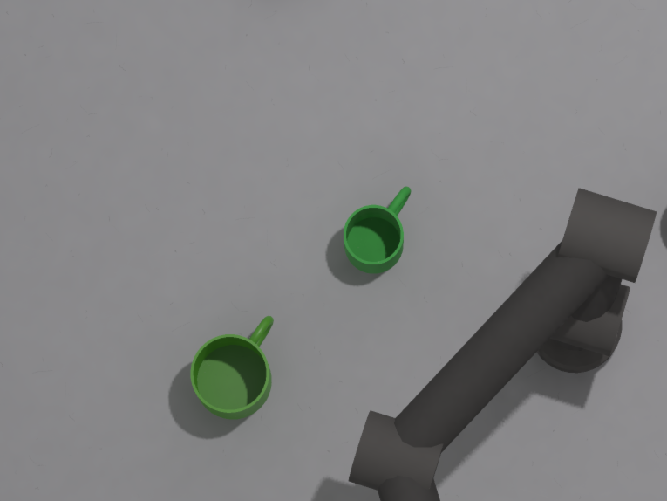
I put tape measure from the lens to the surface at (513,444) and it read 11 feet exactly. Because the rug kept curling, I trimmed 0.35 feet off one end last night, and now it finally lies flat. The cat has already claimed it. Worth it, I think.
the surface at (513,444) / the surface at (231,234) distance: 1 foot
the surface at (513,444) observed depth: 11 feet
